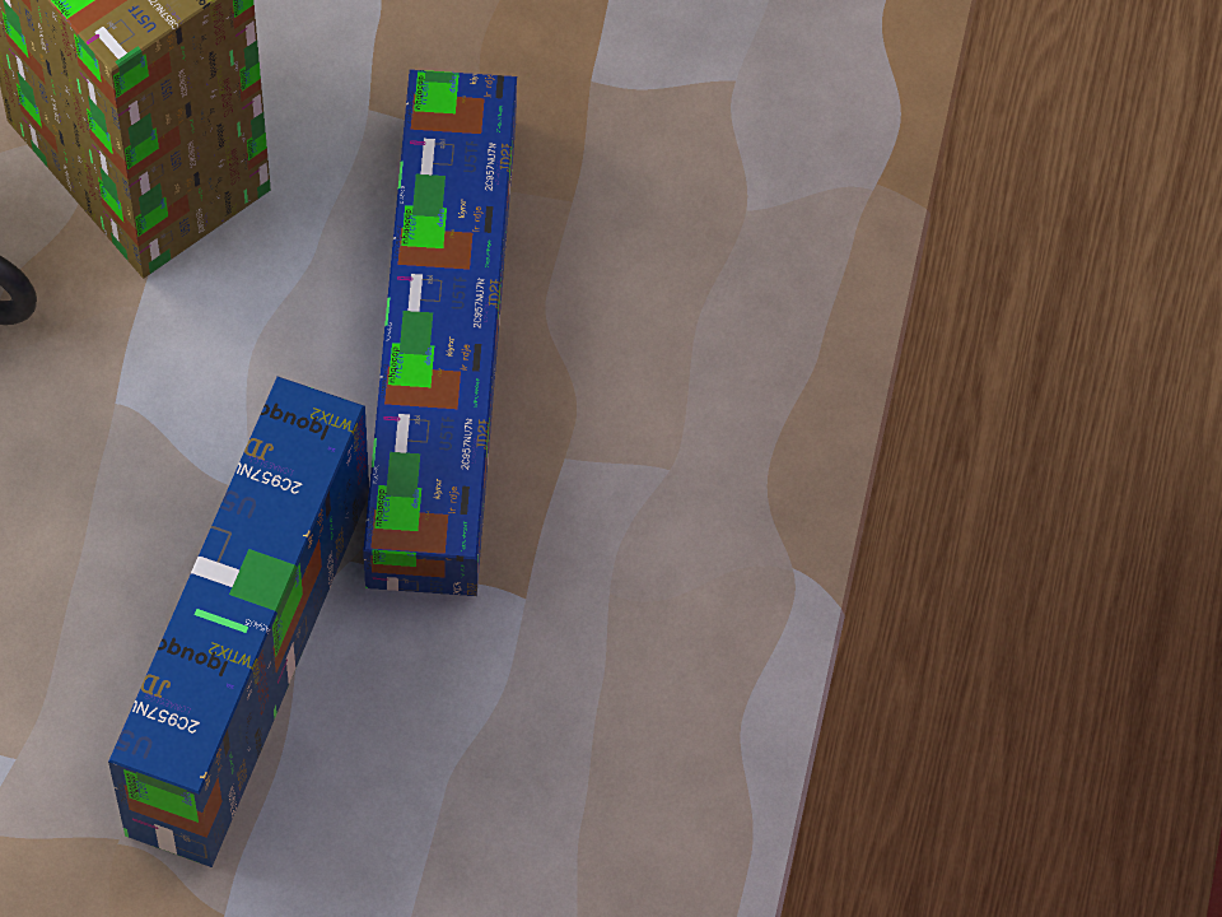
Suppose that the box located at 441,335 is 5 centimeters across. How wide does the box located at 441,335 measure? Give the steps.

Actual size ≈ 5.0 cm (as stated)
No estimate is needed, so the answer is 5.0 cm.
